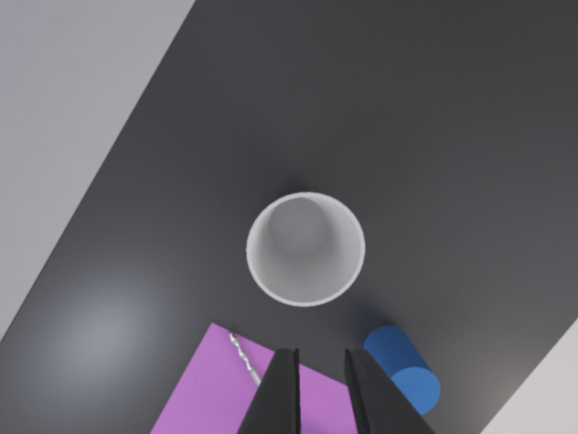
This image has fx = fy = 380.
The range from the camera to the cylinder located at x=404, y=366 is 0.335 m.
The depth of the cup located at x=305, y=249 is 0.376 m.
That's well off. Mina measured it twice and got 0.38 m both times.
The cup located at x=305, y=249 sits 0.38 m from the camera.
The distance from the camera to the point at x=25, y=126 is 1.04 m.
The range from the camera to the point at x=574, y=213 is 0.393 m.
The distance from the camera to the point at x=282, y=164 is 0.365 m.
